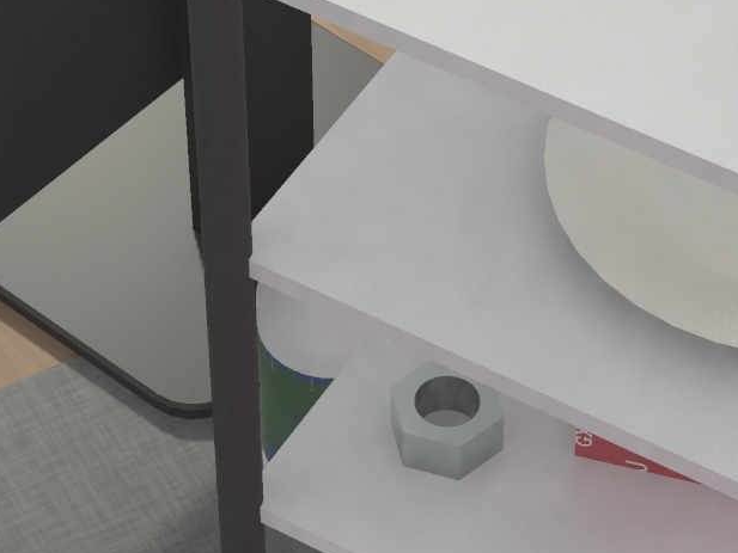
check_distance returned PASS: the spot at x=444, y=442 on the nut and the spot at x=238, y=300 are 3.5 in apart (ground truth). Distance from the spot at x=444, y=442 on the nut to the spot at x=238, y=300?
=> 3.5 in
